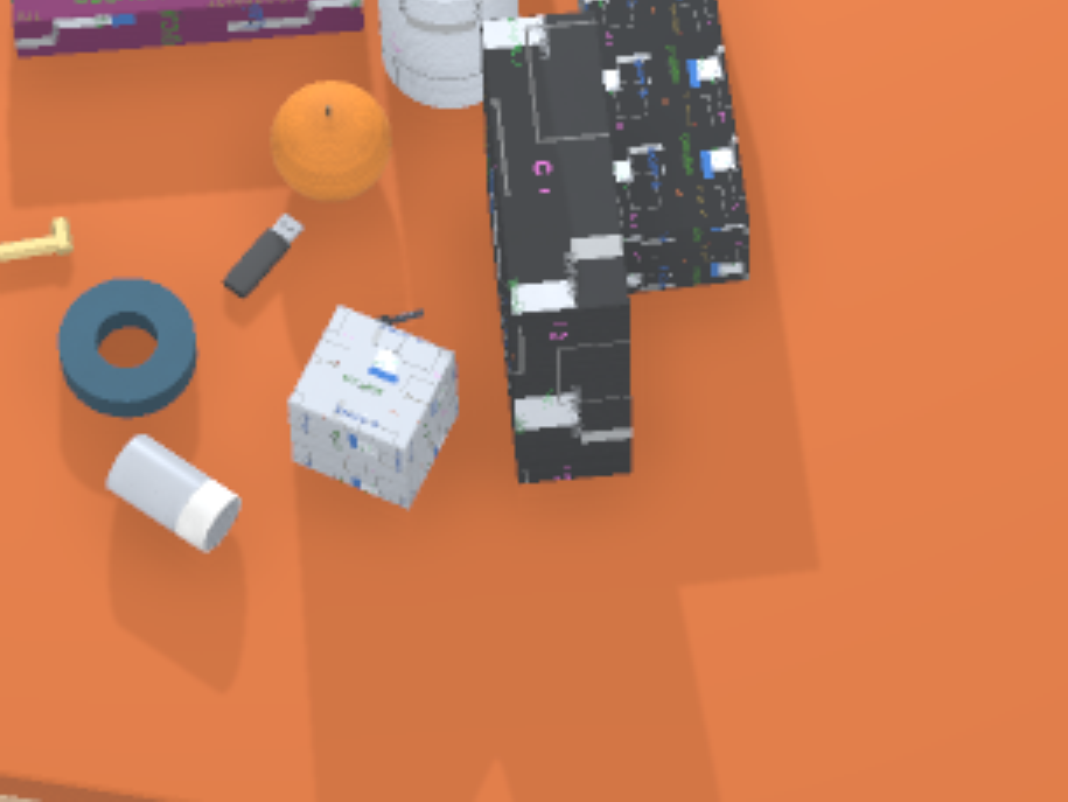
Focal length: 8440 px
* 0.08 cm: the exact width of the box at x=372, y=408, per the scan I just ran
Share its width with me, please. That 0.08 cm doesn't fit this picture. I'd estimate 0.08 metres.
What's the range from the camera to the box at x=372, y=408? 4.23 metres
